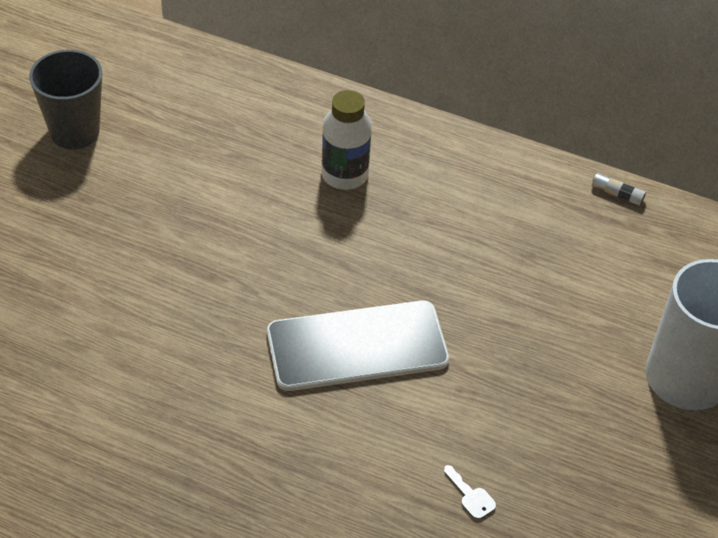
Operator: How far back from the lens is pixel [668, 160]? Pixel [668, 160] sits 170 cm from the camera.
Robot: 170 cm
